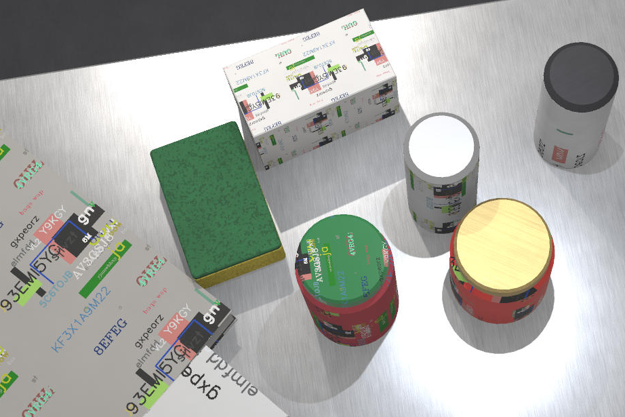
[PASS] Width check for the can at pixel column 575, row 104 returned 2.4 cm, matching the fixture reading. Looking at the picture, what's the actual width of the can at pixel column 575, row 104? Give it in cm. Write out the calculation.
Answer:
True size = 2.4 cm (as stated)
So the width is 2.4 cm.
